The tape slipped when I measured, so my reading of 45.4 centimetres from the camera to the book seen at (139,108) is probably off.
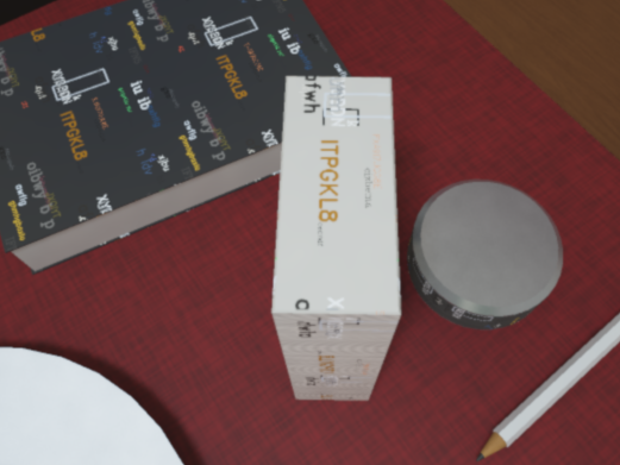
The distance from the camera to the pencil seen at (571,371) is 32.3 centimetres.
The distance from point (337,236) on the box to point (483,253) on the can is 15.9 centimetres.
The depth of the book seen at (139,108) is 37.4 centimetres.
